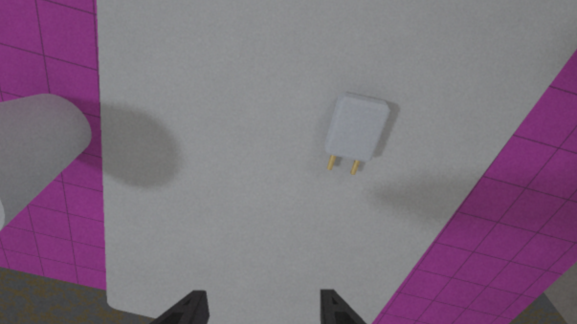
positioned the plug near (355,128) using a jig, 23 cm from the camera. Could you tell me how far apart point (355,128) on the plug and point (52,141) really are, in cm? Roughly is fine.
23 cm

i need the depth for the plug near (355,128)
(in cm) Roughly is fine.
23 cm

